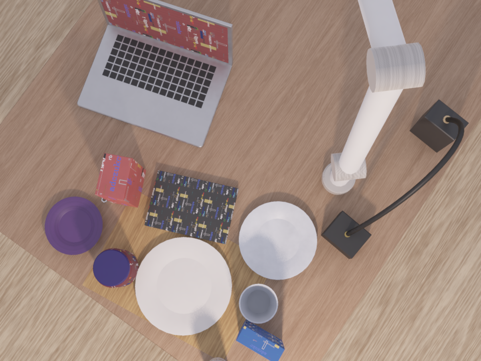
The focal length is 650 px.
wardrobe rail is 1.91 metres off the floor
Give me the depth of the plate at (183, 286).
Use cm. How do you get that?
Physical size: about 22.7 cm
Edge pixels: (149, 252), (217, 320)
Apparent size = sqrt((217 - 149)^2 + (320 - 252)^2) = 96 px
Distance = focal length * physical size / apparent size = 650 * 22.7 / 96 = 153.7 cm
